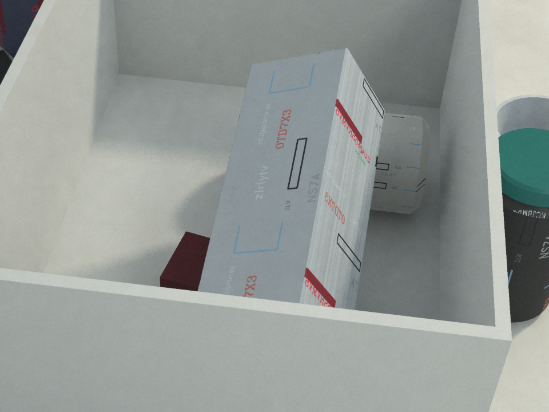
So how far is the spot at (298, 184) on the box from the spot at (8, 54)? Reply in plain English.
From the spot at (298, 184) on the box to the spot at (8, 54) it is 16.6 in.
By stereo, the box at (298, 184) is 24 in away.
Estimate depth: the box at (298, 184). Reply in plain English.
The box at (298, 184) has a depth from the camera of 24 in.
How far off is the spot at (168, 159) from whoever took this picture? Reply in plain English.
The spot at (168, 159) sits 32.4 in from the camera.
